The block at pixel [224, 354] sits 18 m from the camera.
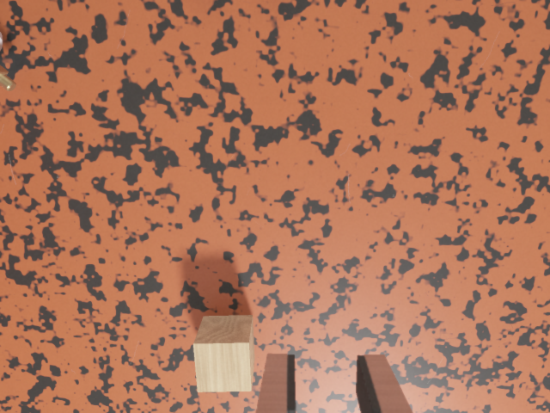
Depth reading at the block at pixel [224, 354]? Roughly 18.5 cm. The 18 m figure must have the wrong number or unit.
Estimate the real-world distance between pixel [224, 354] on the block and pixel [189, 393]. about 5.3 cm
